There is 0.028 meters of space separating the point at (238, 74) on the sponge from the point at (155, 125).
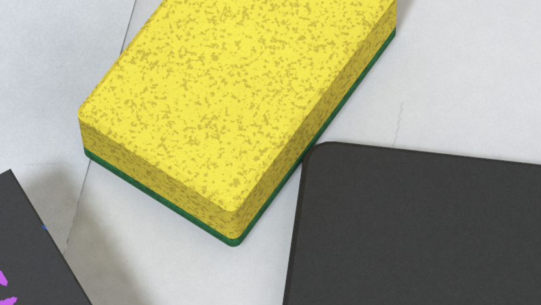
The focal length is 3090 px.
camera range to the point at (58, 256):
0.813 meters.
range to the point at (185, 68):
0.869 meters.
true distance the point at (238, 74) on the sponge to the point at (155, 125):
0.028 meters.
